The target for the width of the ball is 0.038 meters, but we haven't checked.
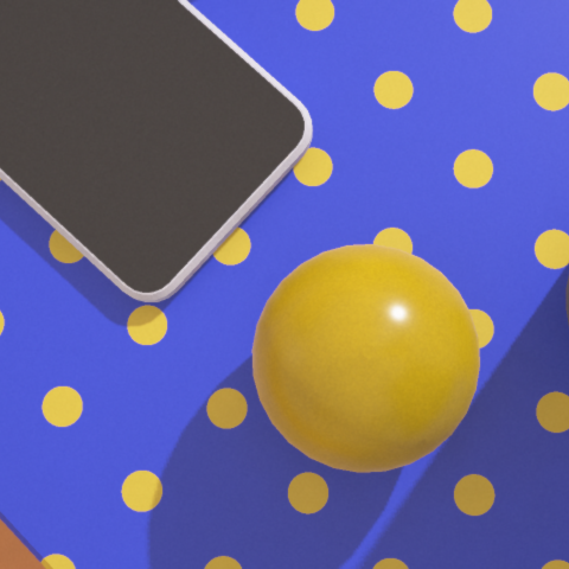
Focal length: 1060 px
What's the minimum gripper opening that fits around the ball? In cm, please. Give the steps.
Depth ~ 25.5 cm
Endpoints: (253, 358), (479, 358)
Span in pixels = 479 - 253 = 226 px
True span = depth * span in pixels / focal length = 25.5 * 226 / 1060 = 5.4 cm
